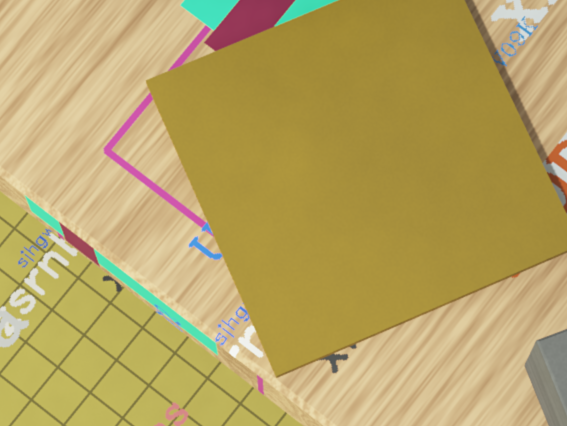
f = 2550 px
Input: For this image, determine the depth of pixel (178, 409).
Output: 51.4 inches
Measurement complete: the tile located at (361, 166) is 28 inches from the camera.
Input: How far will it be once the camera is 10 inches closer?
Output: 18 inches
